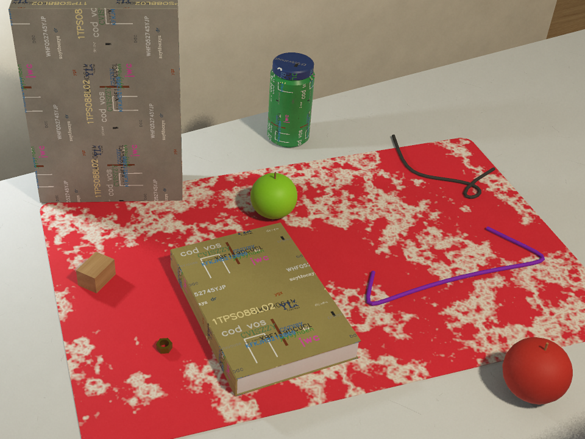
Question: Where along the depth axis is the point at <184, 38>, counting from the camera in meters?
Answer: 1.42

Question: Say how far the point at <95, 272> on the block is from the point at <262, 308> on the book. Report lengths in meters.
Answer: 0.21

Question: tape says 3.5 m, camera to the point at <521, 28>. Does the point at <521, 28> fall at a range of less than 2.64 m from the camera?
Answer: no

